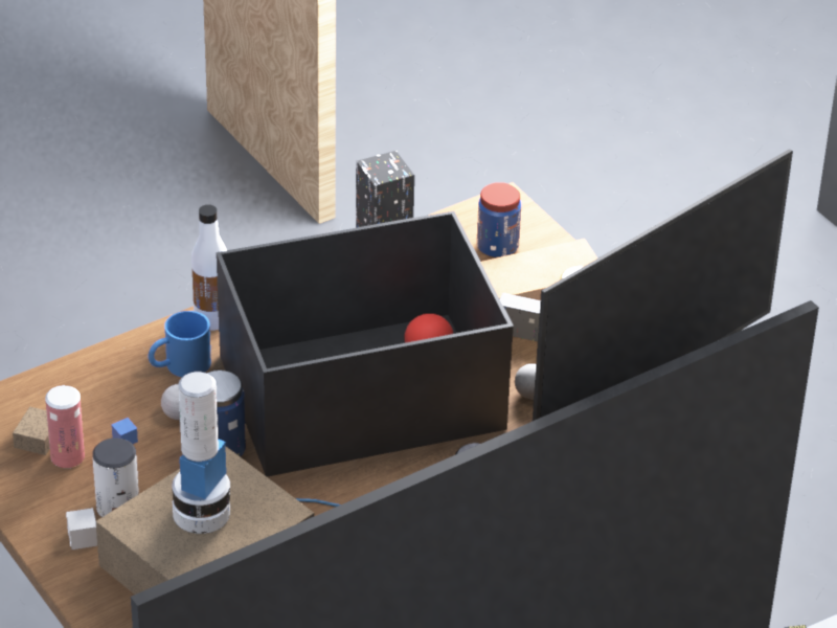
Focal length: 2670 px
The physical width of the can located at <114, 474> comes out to 6 cm.
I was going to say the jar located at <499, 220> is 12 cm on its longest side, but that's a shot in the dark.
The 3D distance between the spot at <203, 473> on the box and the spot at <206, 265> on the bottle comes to 58 cm.
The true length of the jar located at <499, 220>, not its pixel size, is 13 cm.
